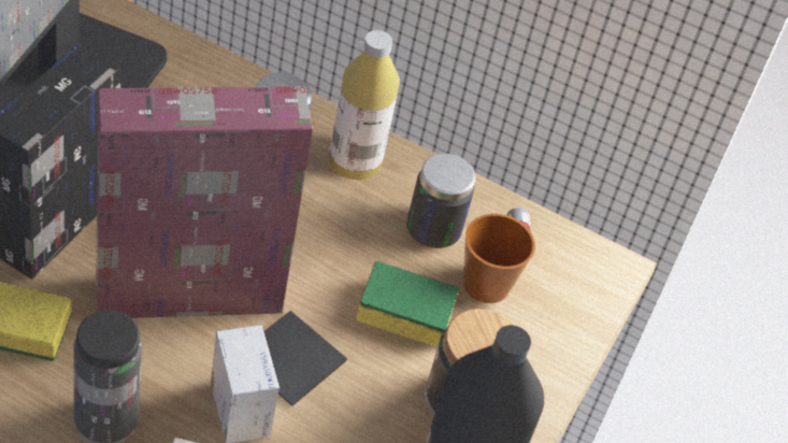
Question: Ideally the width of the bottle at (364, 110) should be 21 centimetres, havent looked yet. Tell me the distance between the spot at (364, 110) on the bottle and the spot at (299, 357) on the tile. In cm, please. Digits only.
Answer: 29

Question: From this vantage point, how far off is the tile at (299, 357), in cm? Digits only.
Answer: 160

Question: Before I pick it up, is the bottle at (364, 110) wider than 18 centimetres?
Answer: No

